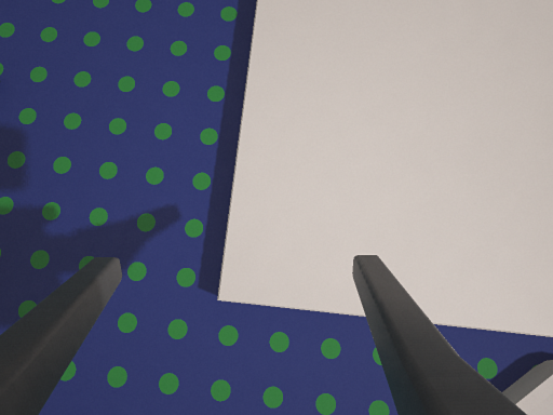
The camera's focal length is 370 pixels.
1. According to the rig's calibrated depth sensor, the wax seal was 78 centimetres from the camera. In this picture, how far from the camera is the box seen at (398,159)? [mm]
The camera is 202 millimeters from the box seen at (398,159).
